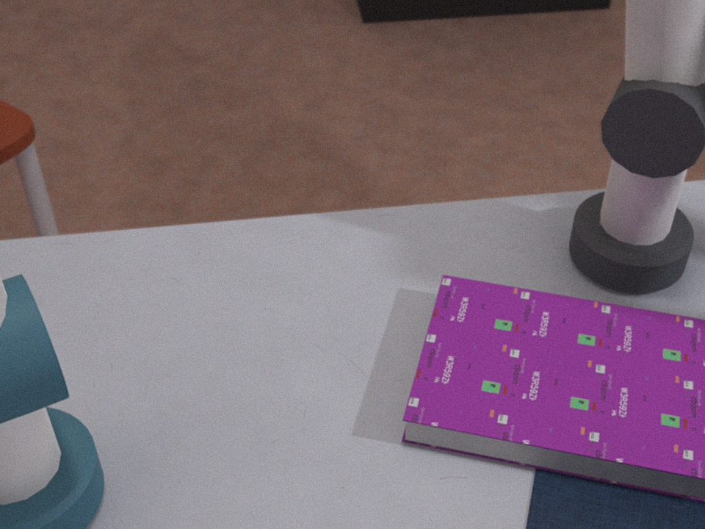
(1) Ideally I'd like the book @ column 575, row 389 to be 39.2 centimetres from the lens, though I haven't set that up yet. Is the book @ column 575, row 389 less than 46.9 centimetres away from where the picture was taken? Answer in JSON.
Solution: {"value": false}
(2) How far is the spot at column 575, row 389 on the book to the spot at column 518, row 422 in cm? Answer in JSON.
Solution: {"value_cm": 4.8}
